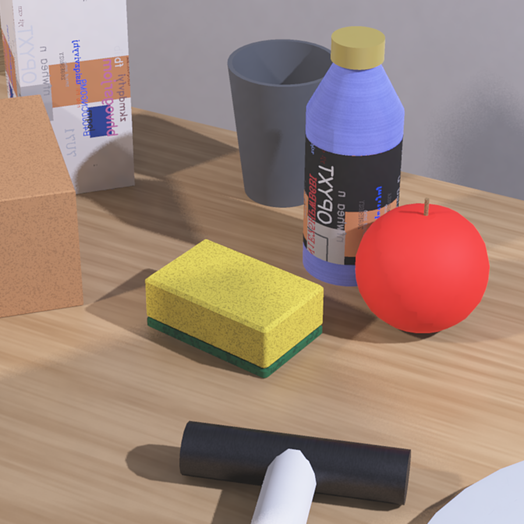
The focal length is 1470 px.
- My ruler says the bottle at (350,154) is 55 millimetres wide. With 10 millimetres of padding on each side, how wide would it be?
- 75 millimetres
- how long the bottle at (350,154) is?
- about 154 millimetres
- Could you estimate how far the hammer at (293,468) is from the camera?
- about 697 millimetres
